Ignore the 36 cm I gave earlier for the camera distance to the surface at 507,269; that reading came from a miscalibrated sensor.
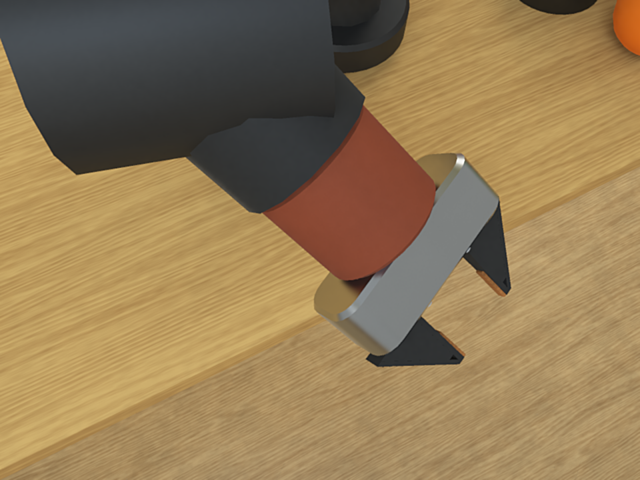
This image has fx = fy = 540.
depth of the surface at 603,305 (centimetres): 136
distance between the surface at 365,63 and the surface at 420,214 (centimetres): 30
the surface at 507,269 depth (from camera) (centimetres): 30
